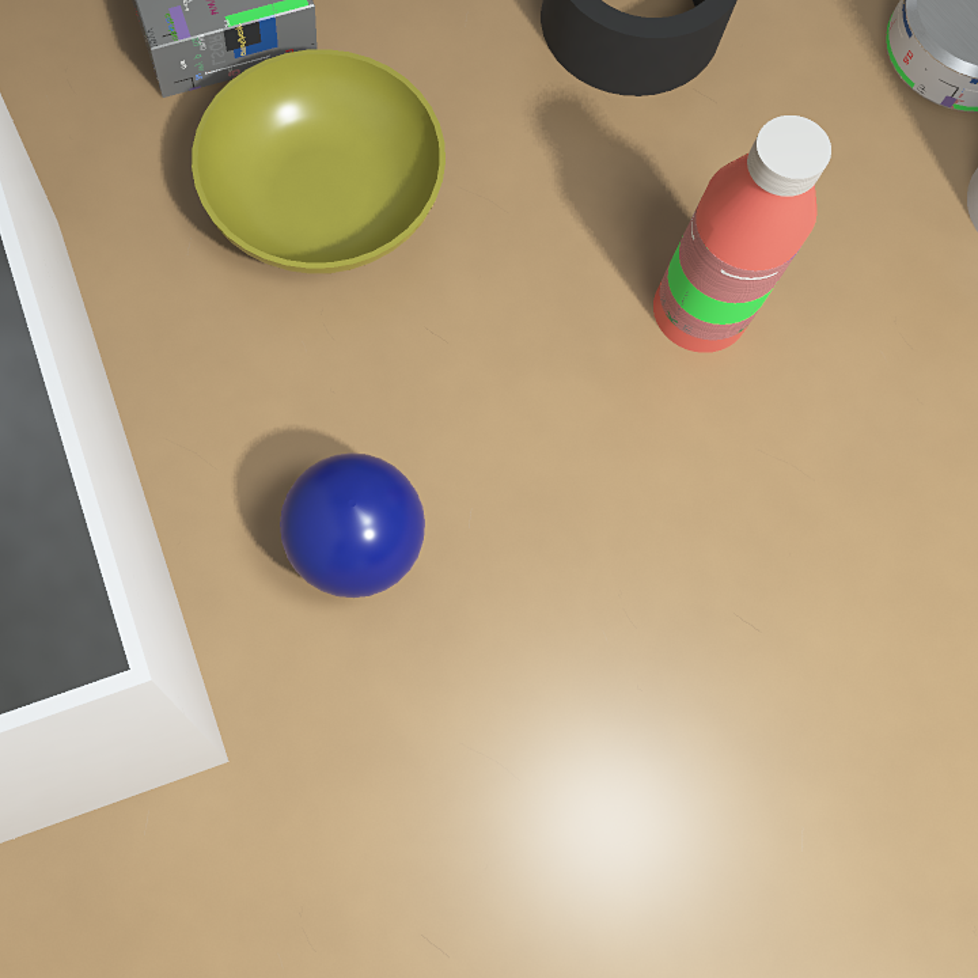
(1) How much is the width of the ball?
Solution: About 6.4 cm.
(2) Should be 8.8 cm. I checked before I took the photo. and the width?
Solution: 8.8 cm.
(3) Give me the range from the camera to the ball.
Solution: About 73.8 cm.
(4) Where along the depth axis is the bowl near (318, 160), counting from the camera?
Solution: About 91.7 cm.
